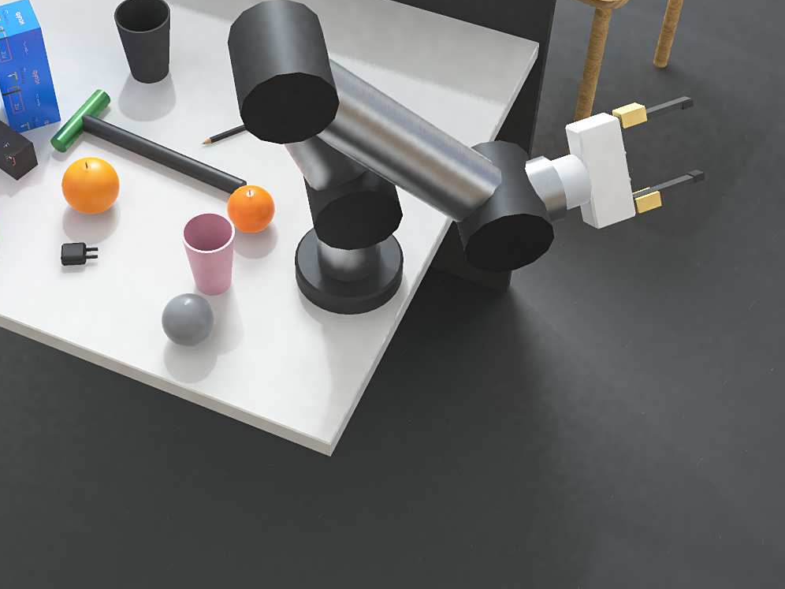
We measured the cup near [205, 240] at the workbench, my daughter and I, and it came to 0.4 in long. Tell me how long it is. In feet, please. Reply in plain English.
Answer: I think there's been a mix-up: it looks like 0.4 feet, not 0.4 in.
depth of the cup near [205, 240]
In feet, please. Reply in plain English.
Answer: Roughly 5.9 feet from the viewpoint.
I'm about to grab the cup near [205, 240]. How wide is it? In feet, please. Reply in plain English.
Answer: 0.2 feet or so.
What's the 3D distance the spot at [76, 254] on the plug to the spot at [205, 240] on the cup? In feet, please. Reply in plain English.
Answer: 0.6 feet or so.
